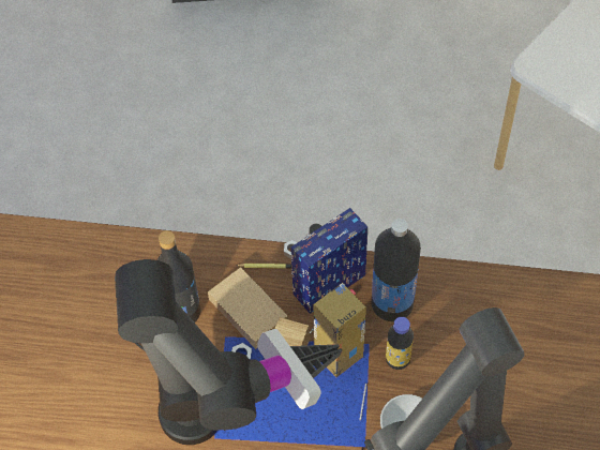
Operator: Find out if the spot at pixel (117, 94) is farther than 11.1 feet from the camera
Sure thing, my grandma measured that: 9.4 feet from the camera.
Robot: No
